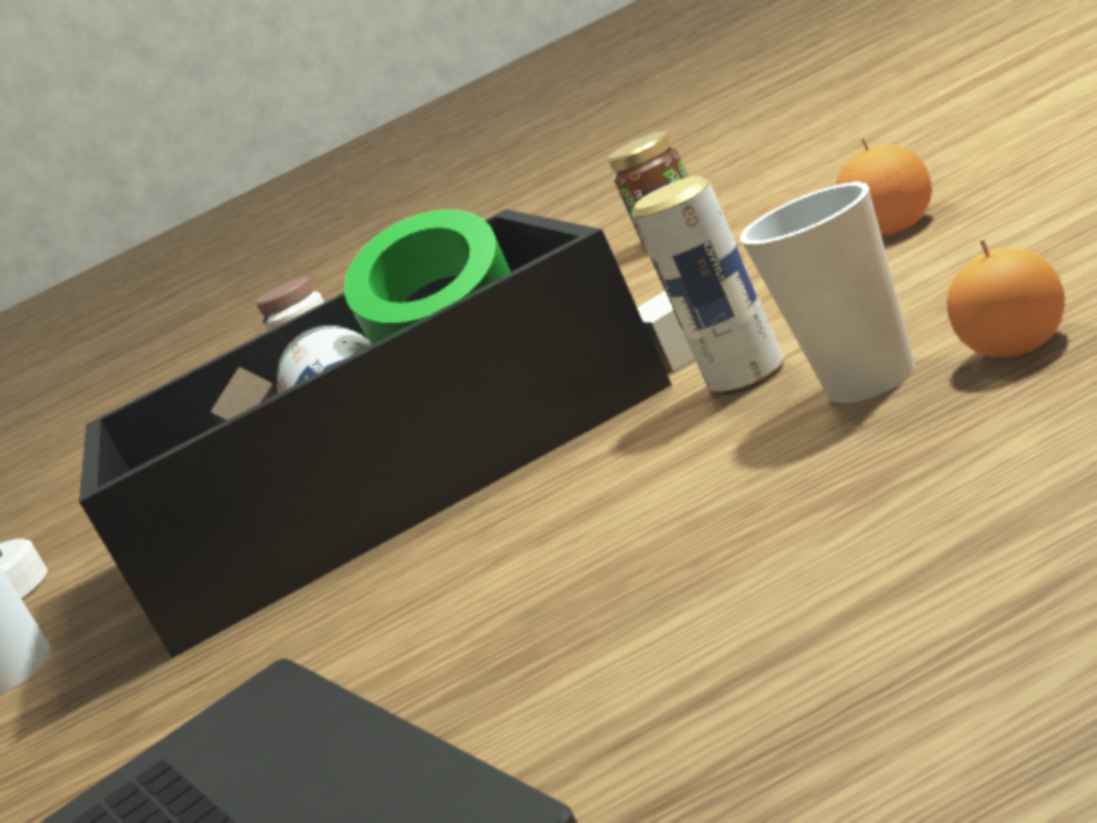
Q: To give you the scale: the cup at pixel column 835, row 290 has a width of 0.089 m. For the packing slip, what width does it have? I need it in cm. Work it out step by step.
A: Physical size: about 8.9 cm (given)
So the width is 8.9 cm.
